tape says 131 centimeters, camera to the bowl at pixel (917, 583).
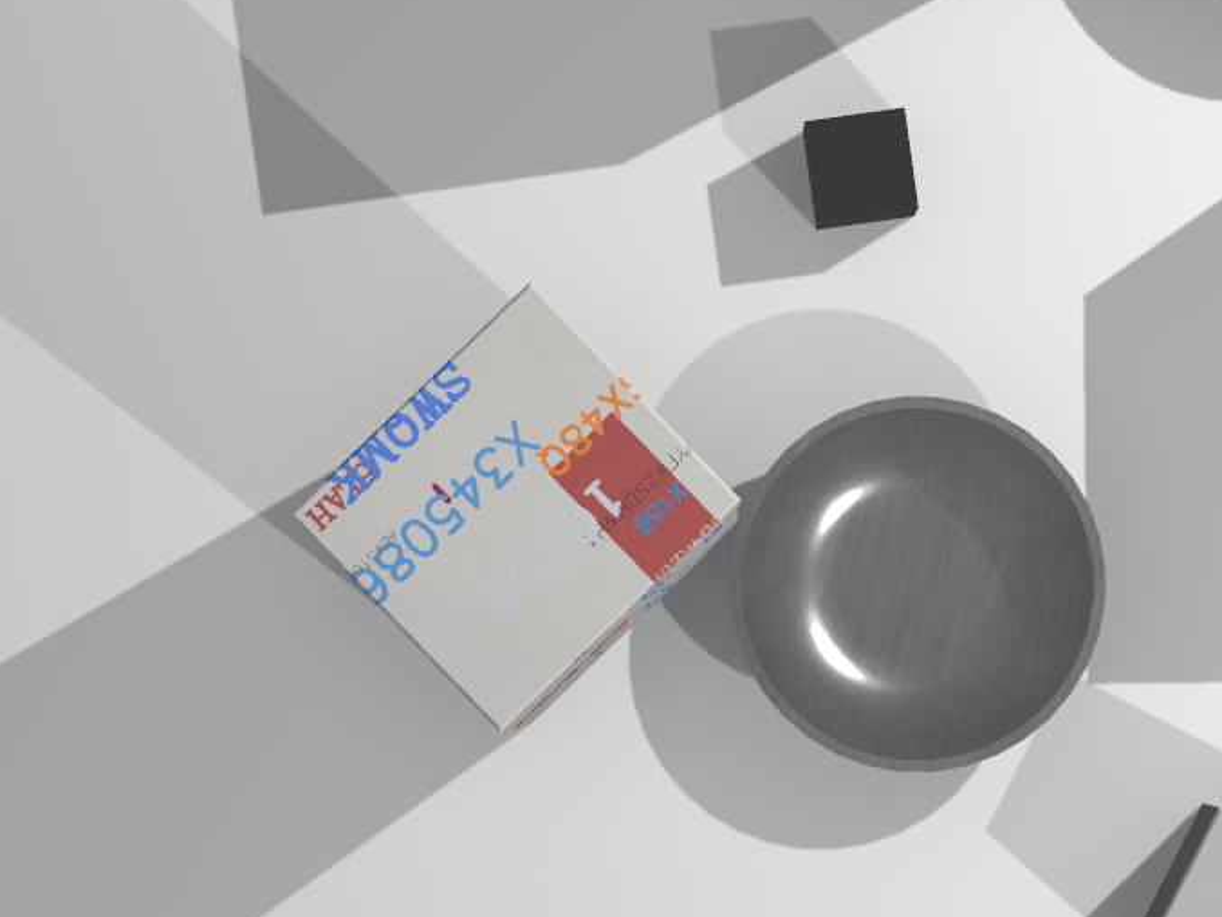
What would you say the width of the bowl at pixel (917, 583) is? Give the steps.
Depth ≈ 131.0 cm (from the question)
Opposite edges: (730, 584), (1103, 584)
Size in the image = 1103 − 730 = 373 px
Focal length ≈ 5160 px
Physical size = depth × size in the image ÷ focal length = 131.0 × 373 ÷ 5160 = 9.5 cm
